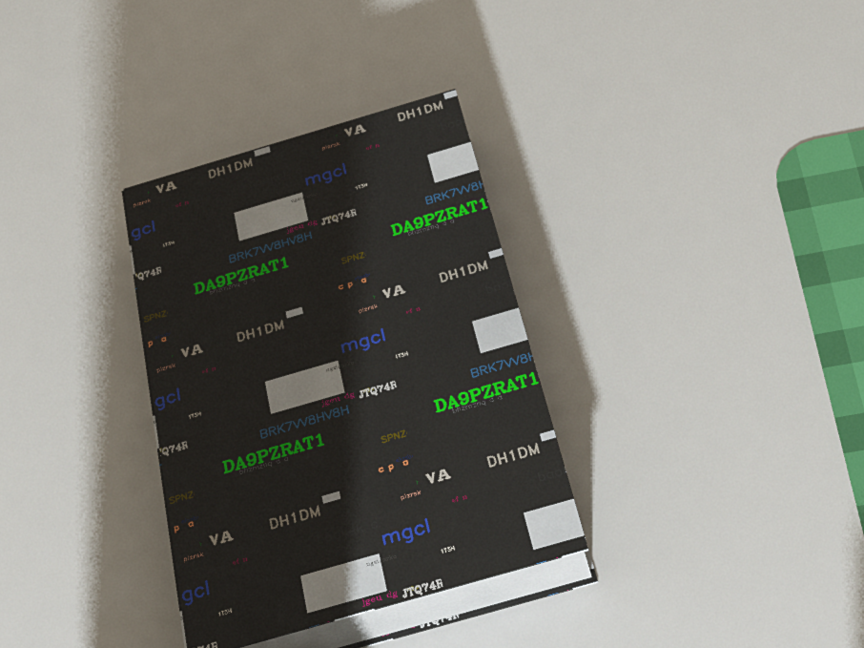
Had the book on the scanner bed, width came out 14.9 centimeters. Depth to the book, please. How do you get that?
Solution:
True size = 14.9 cm (given)
Opposite edges: (157, 442), (527, 335)
Apparent size = √((527 − 157)² + (442 − 335)²) = 385 px
Focal length ≈ 1650 px
Depth = focal length × true size / apparent size = 1650 × 14.9 / 385 = 63.9 cm
